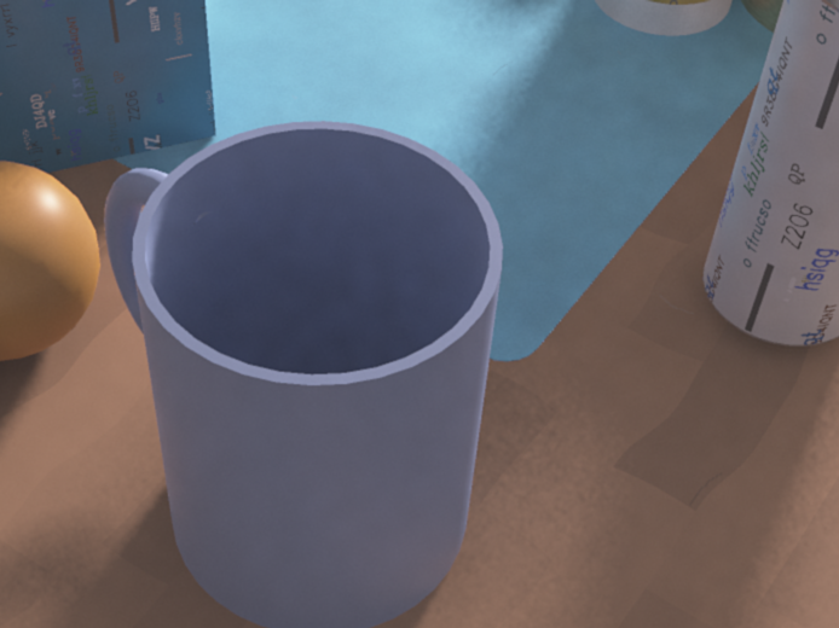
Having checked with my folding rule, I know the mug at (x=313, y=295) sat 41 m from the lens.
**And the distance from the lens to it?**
Roughly 40.9 centimetres. The 41 m figure must have the wrong number or unit.

